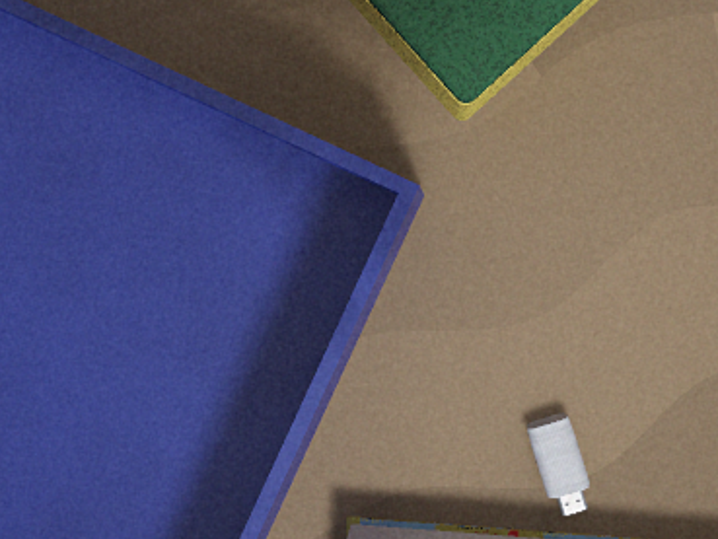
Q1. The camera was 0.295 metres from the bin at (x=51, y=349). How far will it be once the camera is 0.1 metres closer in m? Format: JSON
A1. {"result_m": 0.195}

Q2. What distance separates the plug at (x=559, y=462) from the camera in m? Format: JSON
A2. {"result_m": 0.27}

